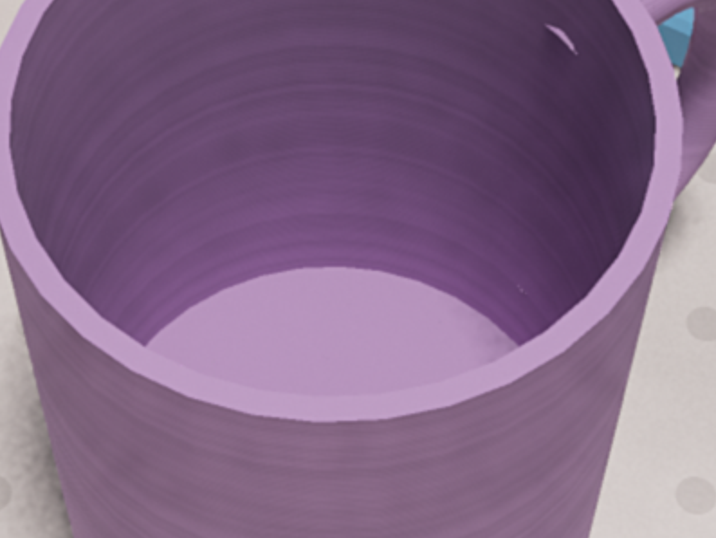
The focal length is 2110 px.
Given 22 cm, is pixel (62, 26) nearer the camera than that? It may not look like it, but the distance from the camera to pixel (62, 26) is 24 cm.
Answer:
no
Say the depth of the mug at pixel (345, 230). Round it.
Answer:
31 cm
